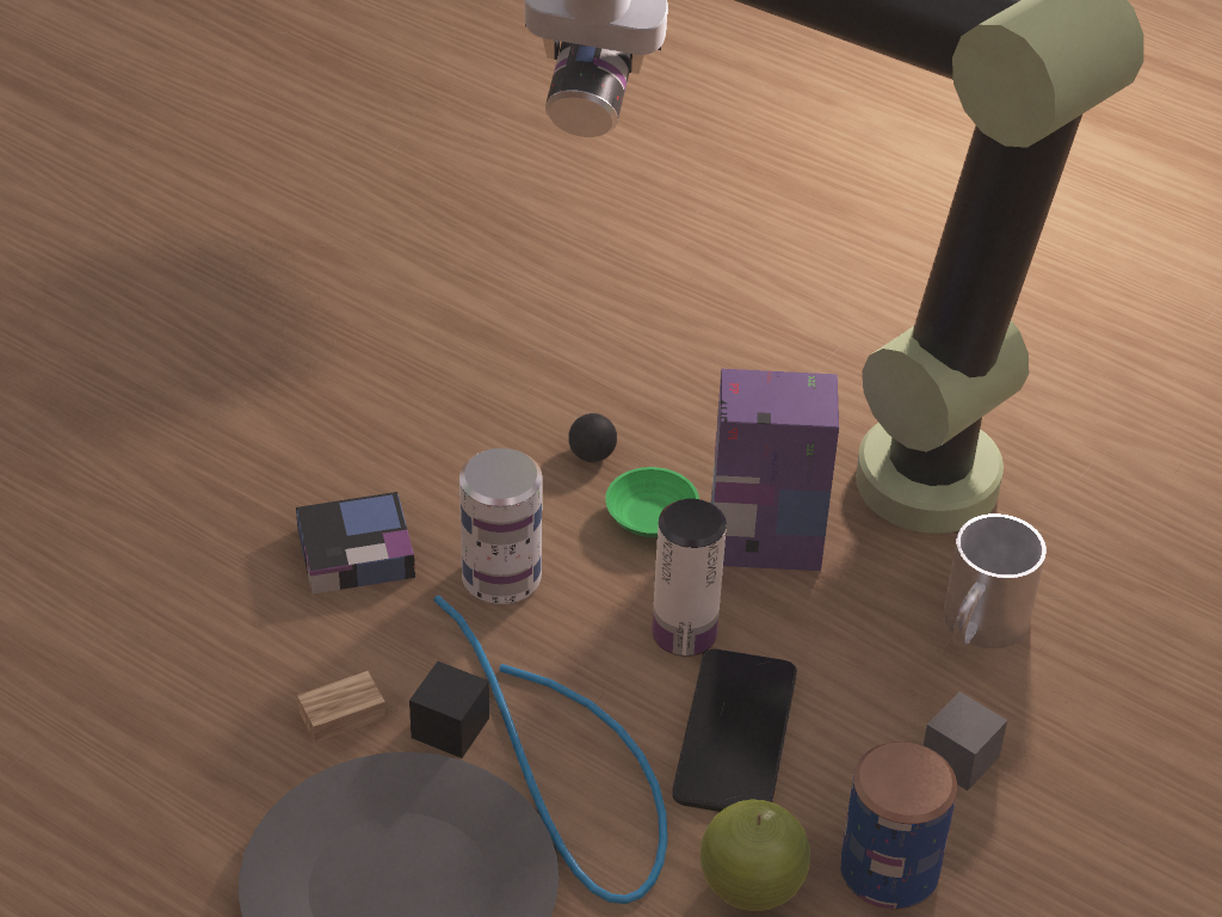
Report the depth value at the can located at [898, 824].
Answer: Approximately 1.66m.
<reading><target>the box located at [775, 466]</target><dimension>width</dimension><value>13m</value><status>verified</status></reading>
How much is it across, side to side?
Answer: I think there's been a mix-up: it looks like 0.1m, not 13m.
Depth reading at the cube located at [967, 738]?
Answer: 1.8m, roughly.
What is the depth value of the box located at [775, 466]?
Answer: 1.9m from the camera.
